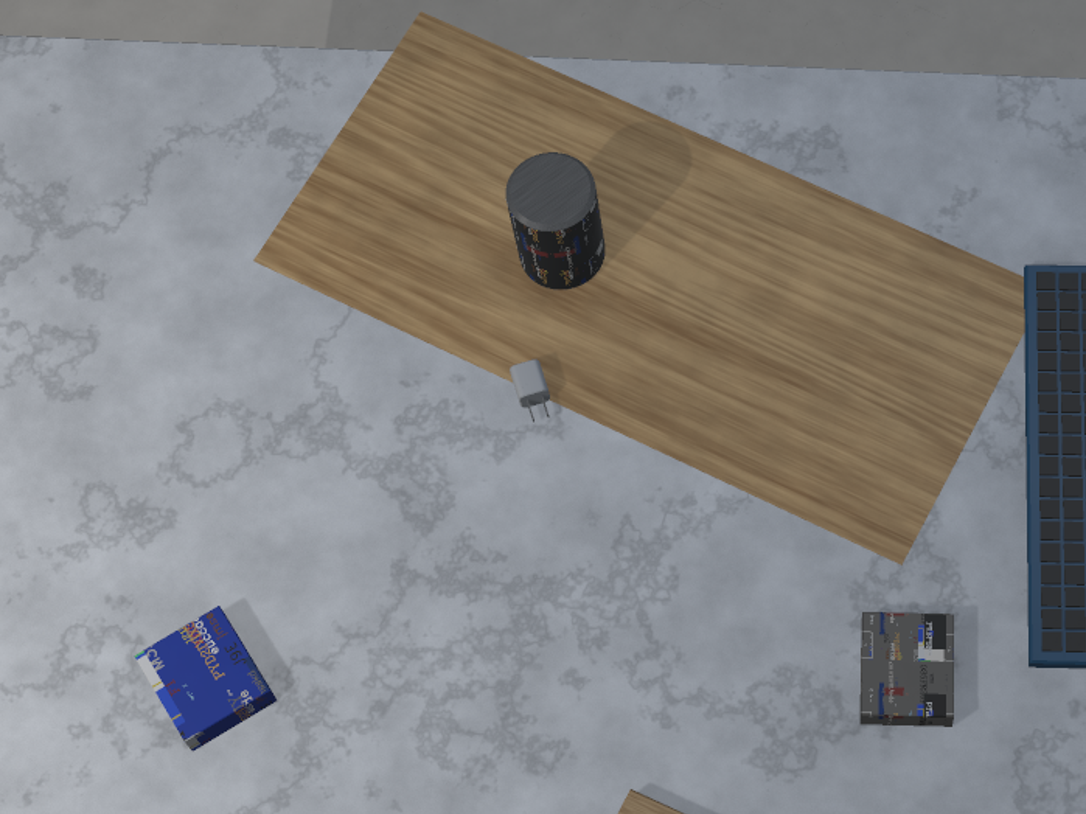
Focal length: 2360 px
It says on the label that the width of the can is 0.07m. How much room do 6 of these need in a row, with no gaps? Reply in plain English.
That comes to 0.42m.
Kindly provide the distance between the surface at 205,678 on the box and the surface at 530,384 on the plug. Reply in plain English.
It comes to 0.35m.
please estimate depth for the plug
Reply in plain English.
Depth: 1.93m.
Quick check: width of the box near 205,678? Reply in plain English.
0.07m wide.
